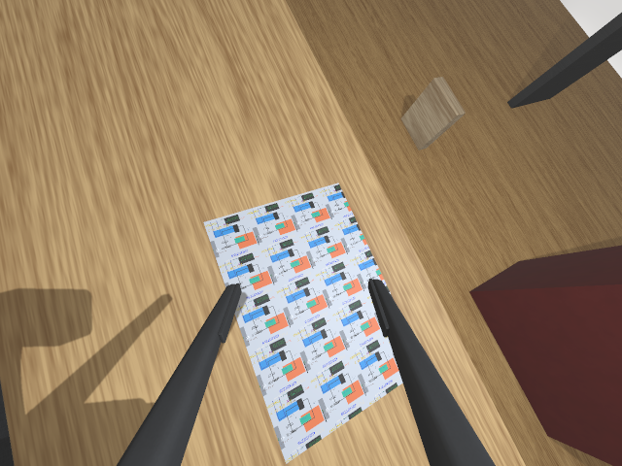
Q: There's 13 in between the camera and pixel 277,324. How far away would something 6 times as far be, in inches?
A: 78 in
